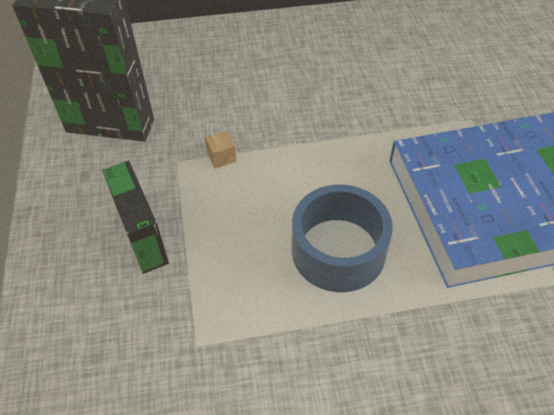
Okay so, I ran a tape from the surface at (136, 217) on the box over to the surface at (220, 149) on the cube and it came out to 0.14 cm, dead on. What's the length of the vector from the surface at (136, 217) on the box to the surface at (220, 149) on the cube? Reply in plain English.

About 0.145 m, going by the photo. Is 0.14 cm a typo?

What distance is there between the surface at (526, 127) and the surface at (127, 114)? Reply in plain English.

About 0.437 m, straight-line.

